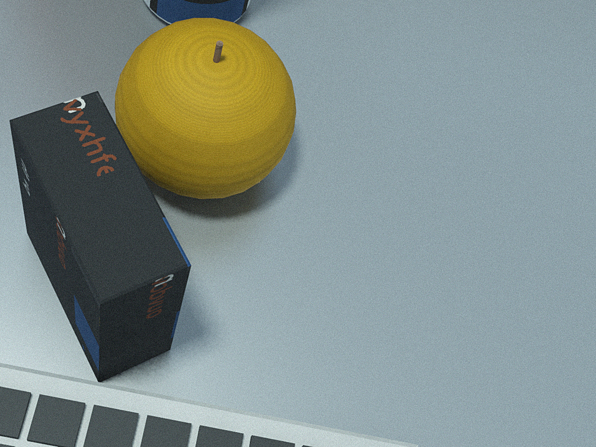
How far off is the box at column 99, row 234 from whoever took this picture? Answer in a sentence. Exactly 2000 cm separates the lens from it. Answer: That 2000 cm doesn't fit this picture. I'd estimate 26.6 cm.
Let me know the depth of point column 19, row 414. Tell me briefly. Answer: Close to 30.4 cm.
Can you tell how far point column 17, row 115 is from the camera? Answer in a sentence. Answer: It's 37.3 cm away.
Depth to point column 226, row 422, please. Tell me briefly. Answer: About 32.1 cm.
